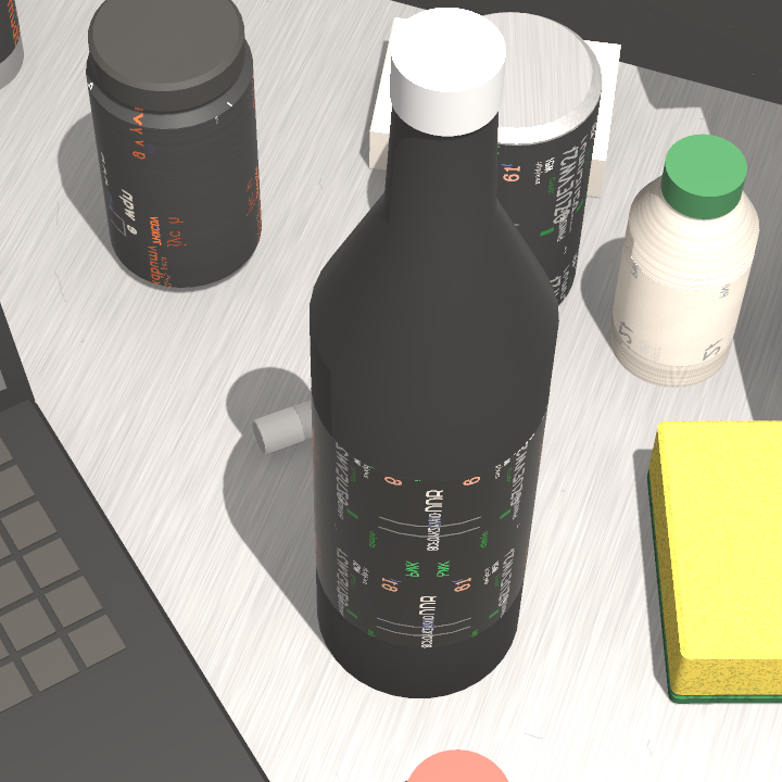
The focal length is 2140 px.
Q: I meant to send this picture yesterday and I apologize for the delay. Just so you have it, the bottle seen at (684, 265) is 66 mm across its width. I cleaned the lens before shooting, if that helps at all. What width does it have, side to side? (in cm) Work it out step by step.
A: Physical span ≈ 6.6 cm (from the question)
Answer: 6.6 cm
